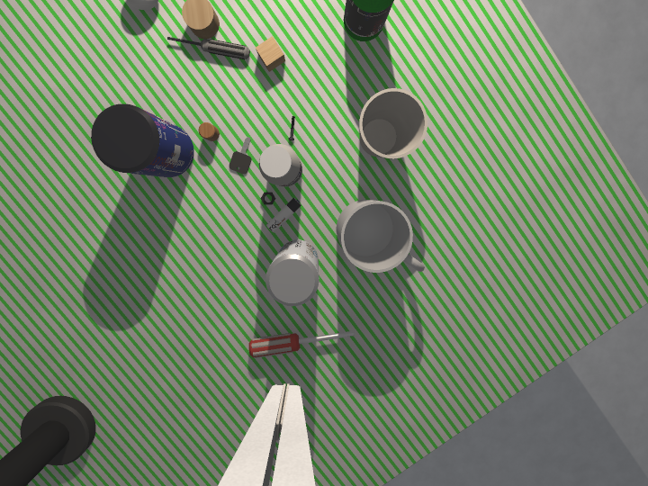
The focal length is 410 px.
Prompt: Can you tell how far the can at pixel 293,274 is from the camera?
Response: ~39.9 centimetres

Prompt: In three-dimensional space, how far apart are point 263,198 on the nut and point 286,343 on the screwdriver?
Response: ~18.8 centimetres

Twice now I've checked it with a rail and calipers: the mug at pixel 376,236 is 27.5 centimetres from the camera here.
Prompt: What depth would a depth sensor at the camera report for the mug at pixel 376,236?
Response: 27.5 centimetres

